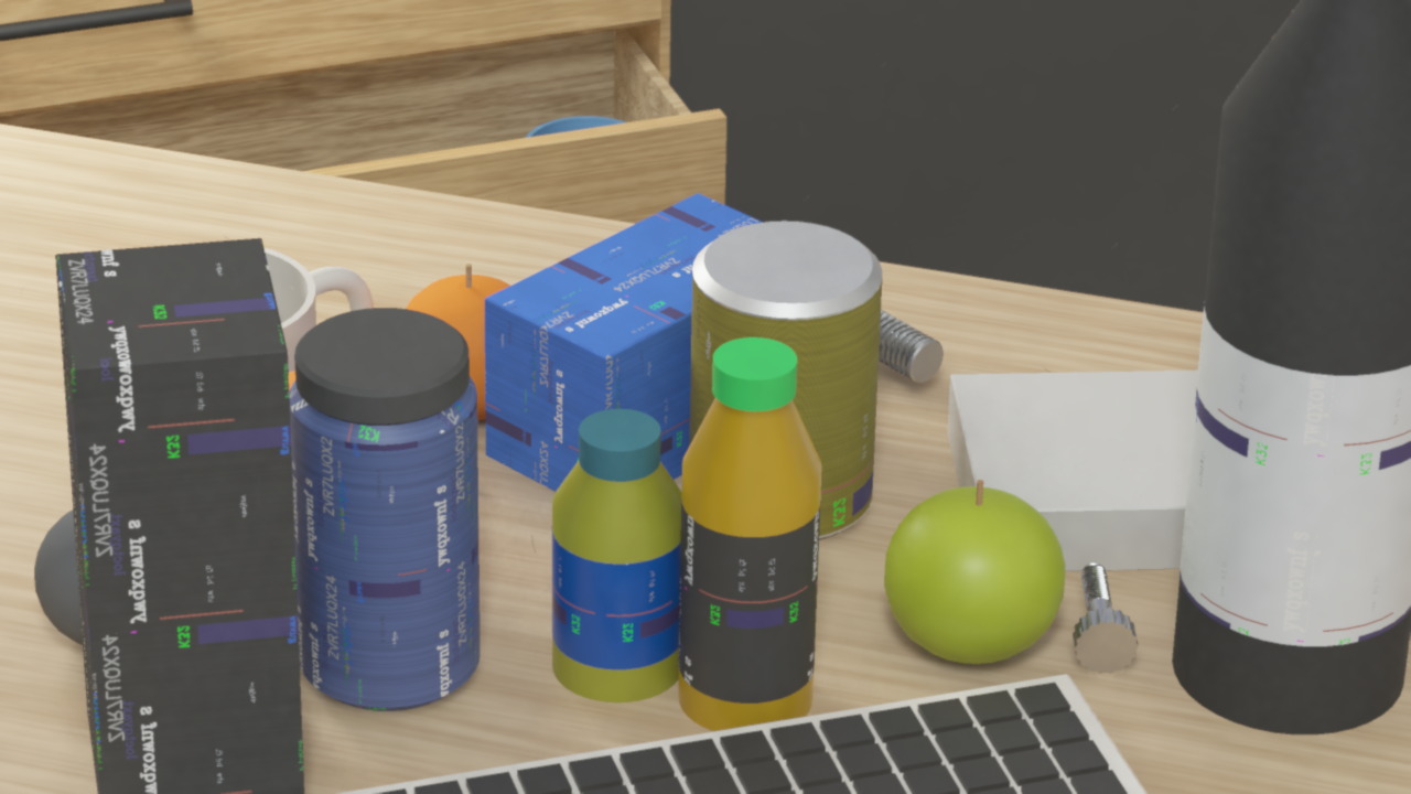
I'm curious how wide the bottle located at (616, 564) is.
5 centimetres.

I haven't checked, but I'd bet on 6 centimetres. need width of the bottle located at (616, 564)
5 centimetres.

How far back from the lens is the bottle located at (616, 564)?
153 centimetres.

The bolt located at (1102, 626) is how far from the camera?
158 centimetres.

